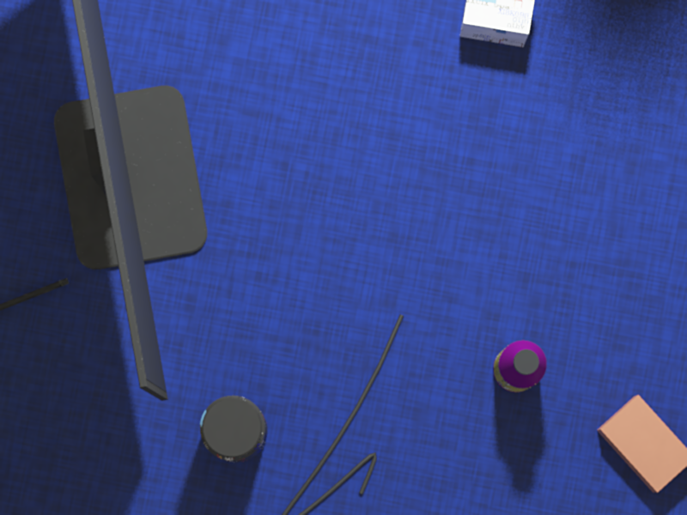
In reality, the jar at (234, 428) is 0.08 meters wide.
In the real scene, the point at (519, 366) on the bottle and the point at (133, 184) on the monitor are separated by 0.57 meters, point to point.
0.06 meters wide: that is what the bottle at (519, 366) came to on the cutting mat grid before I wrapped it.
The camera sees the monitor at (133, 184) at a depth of 3.44 meters.
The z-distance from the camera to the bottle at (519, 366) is 3.24 meters.
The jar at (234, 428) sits 3.27 meters from the camera.
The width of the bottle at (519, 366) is 0.06 meters.
